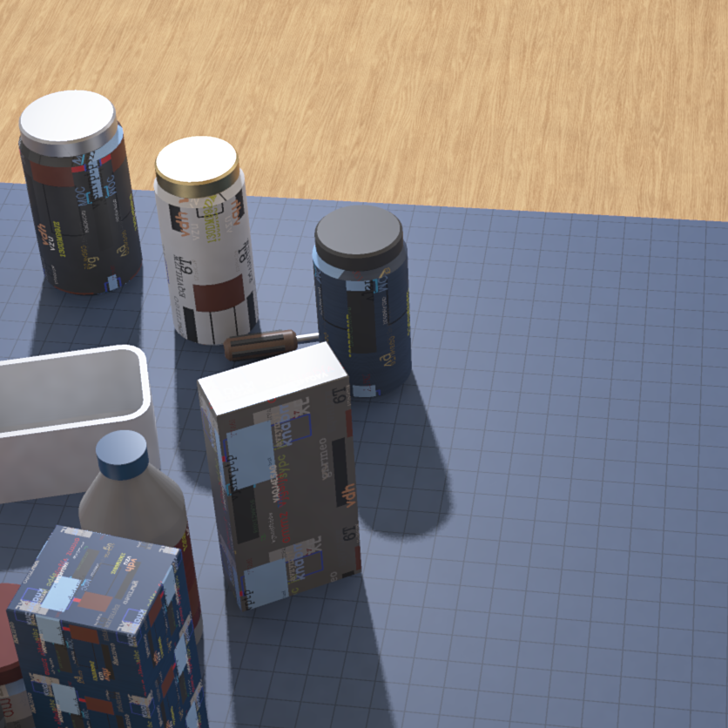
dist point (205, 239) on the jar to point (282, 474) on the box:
0.26 metres.
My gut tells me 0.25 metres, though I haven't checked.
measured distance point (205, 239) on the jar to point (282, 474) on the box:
0.26 metres.
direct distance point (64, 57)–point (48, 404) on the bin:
1.86 metres.
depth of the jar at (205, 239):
1.36 metres.
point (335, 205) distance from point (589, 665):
0.53 metres.
